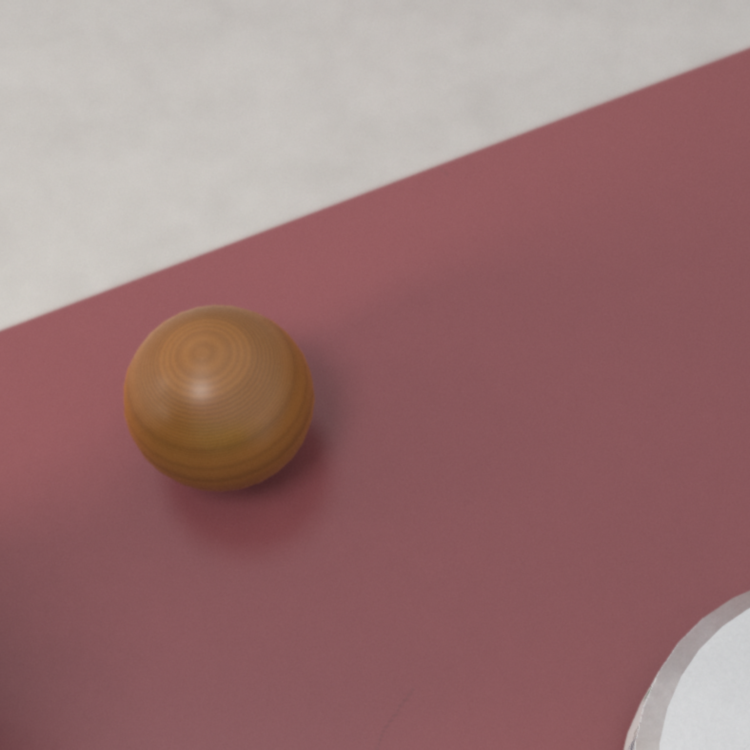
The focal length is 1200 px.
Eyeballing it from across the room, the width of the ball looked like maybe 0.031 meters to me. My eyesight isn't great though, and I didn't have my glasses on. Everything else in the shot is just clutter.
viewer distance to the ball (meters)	0.253
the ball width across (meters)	0.041
